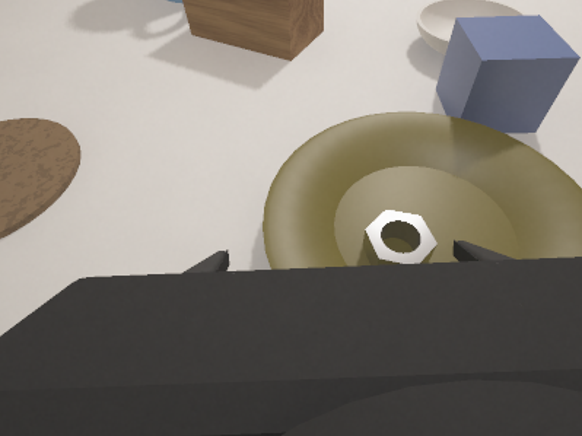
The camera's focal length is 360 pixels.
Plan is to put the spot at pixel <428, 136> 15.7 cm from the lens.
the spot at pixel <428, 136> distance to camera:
19.5 cm.
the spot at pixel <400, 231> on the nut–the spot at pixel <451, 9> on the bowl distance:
22.9 cm.
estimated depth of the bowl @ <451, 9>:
28.1 cm.
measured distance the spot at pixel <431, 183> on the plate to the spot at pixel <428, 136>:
2.9 cm.
